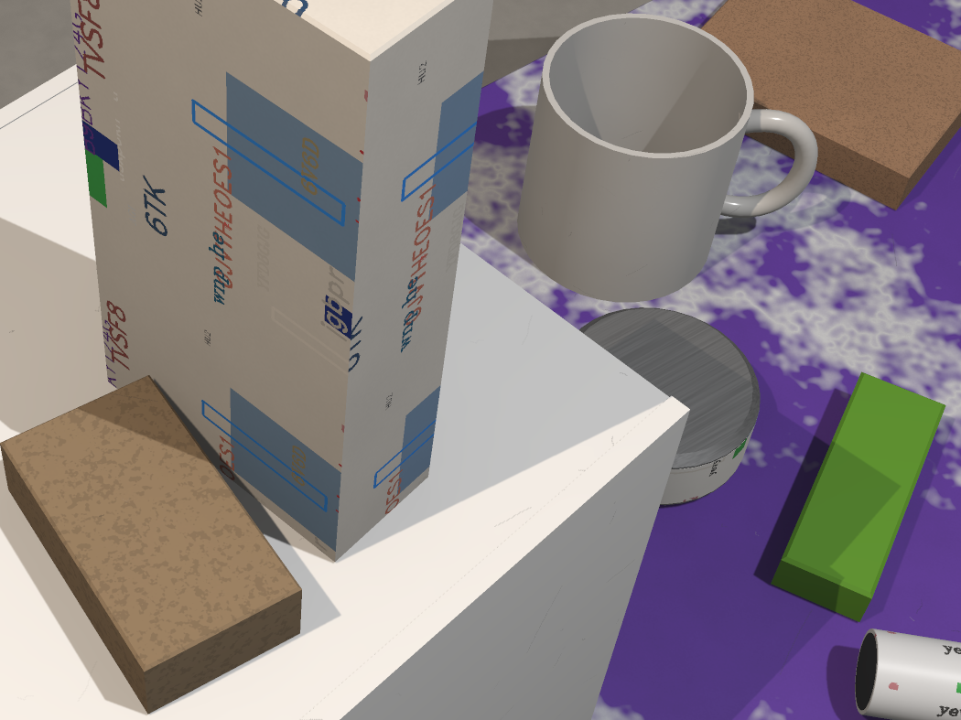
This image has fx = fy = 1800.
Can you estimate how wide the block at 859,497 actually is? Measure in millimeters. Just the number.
37
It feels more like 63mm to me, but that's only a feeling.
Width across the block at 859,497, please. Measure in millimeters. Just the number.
37
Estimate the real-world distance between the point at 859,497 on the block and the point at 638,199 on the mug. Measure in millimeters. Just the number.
154
